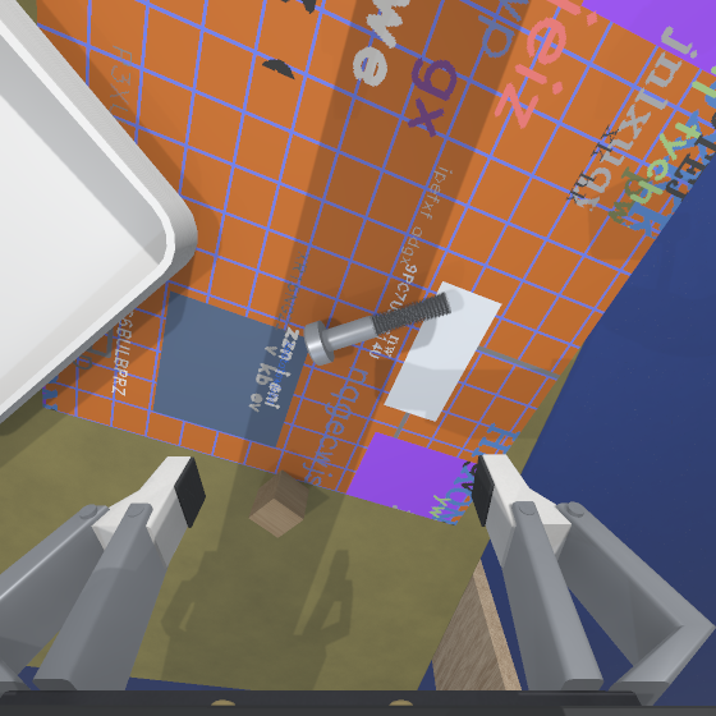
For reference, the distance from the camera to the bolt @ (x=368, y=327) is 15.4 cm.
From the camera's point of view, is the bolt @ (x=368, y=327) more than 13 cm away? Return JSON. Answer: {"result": true}
